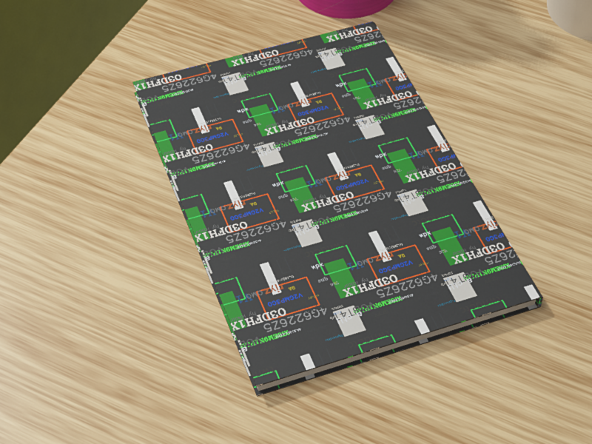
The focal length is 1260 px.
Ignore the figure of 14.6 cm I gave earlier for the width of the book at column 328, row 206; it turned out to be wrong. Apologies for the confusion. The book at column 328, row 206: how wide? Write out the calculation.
Depth ≈ 65.0 cm
Endpoints: (197, 250), (450, 148)
Apparent size = √((450 - 197)² + (250 - 148)²) = 273 px
Actual size = depth × apparent size / focal length = 65.0 × 273 / 1260 = 14.1 cm
